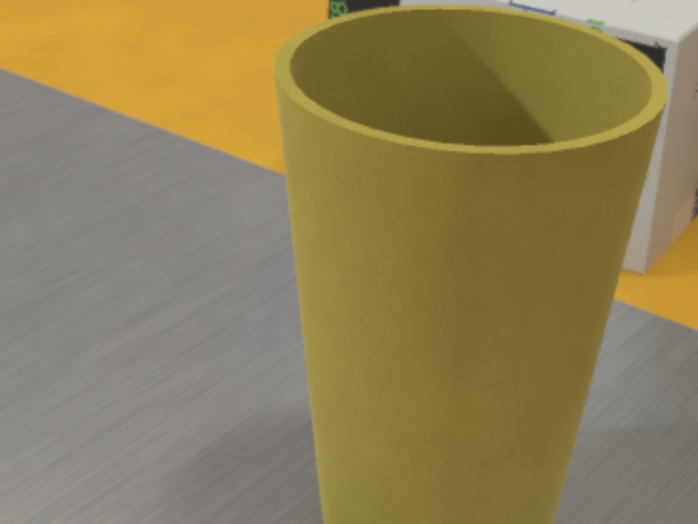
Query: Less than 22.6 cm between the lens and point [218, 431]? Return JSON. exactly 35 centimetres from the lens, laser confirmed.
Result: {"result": false}
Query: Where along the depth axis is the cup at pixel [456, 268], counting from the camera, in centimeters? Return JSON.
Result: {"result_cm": 25.5}
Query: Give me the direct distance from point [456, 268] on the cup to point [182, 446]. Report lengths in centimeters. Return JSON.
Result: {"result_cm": 11.5}
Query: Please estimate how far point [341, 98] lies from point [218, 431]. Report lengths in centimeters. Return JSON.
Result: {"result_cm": 9.5}
